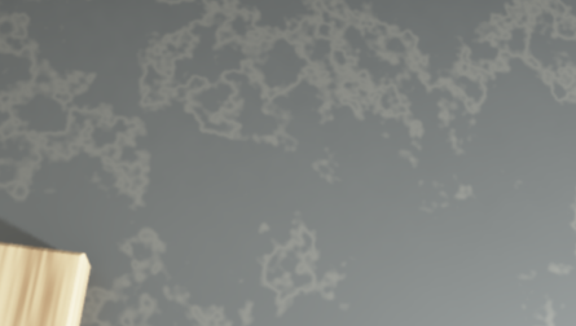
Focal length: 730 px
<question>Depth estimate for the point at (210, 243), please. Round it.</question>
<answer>Maybe 13 inches.</answer>
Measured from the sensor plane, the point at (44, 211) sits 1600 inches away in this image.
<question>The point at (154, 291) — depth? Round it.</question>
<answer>Roughly 12 inches.</answer>
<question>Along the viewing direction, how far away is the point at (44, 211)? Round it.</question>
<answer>I think there's been a mix-up: it looks like 13 inches, not 1600 inches.</answer>
